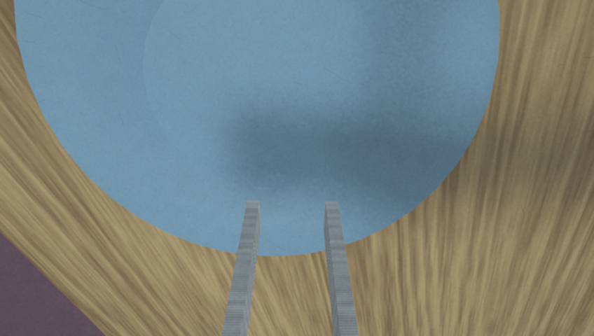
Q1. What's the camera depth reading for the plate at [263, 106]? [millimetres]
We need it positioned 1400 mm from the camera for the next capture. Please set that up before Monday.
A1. Roughly 171 mm

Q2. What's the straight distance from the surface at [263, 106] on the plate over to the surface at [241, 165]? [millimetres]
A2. Roughly 40 mm

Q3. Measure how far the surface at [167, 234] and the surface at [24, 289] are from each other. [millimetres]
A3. Roughly 1659 mm

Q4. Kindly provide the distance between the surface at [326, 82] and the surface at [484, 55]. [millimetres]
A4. Roughly 70 mm

